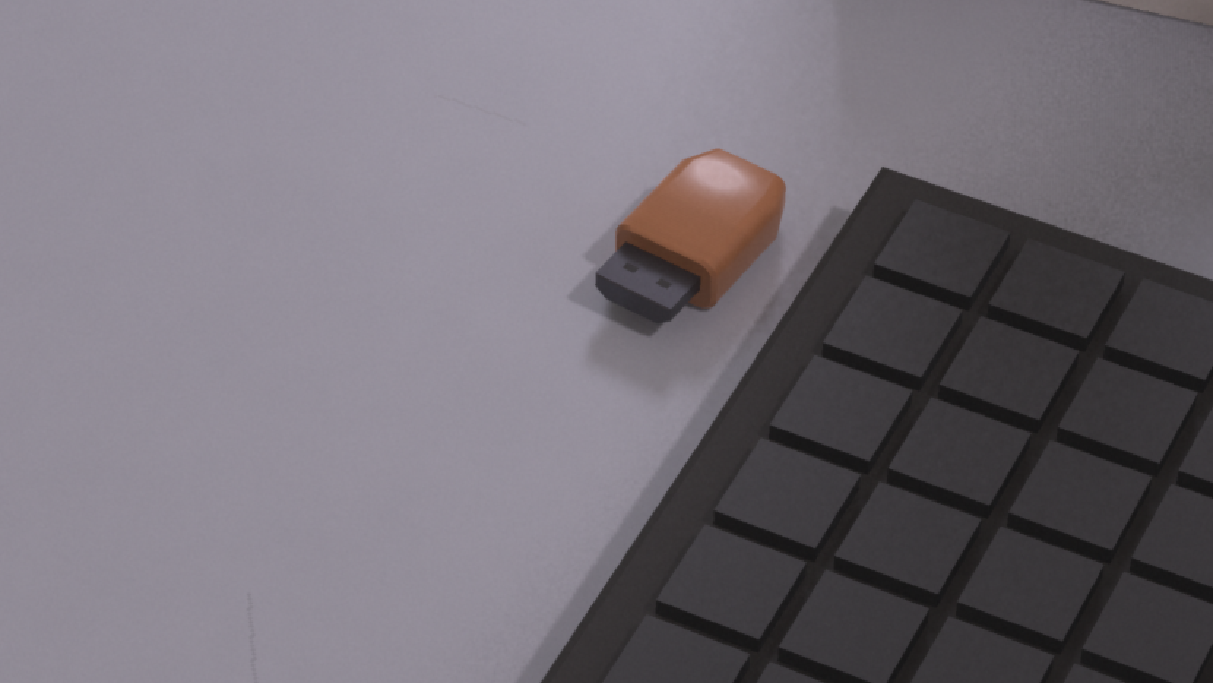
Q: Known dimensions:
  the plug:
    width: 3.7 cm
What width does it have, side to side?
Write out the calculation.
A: Physical size ~ 3.7 cm (as stated)
No estimate is needed, so the answer is 3.7 cm.
